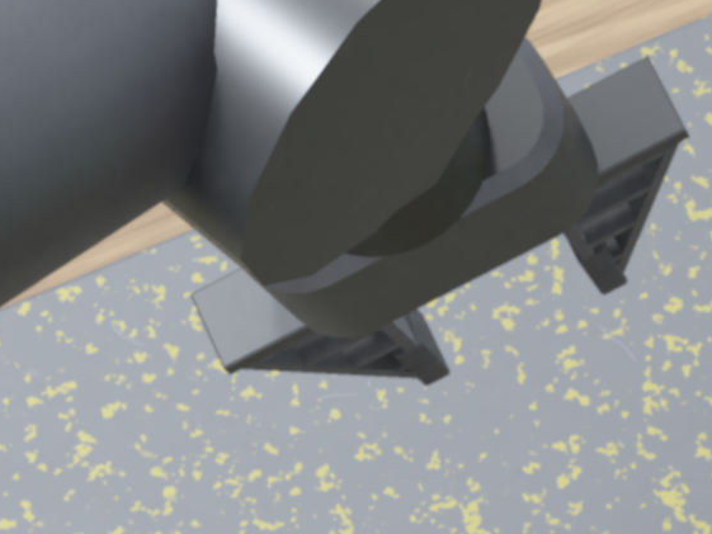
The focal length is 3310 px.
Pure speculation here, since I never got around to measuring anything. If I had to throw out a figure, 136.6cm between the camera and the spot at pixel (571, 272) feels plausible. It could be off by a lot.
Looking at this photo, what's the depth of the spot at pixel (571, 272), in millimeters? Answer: 1078
